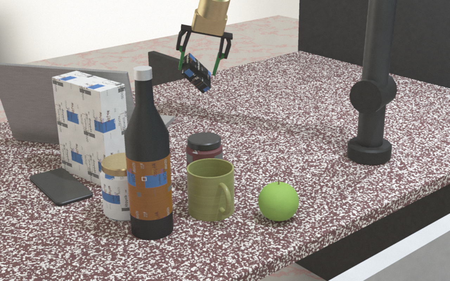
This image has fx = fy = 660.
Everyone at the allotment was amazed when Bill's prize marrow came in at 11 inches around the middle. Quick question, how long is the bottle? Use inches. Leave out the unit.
12
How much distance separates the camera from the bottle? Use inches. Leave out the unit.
43
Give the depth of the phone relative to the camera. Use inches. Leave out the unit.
53
